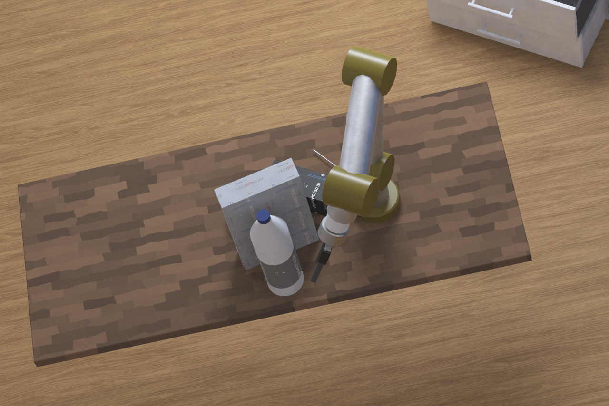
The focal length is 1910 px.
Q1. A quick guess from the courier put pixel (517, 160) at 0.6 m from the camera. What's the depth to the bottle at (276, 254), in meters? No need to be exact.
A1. About 4.3 m

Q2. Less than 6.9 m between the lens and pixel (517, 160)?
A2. Yes

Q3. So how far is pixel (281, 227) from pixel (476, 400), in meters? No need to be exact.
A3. About 1 m

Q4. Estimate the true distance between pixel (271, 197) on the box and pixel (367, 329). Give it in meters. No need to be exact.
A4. About 0.9 m

